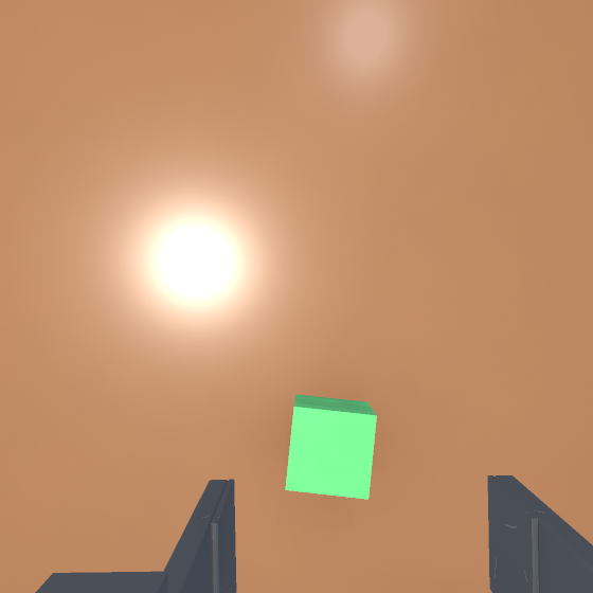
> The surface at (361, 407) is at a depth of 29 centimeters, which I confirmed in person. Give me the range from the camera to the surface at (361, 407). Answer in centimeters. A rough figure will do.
29 centimeters
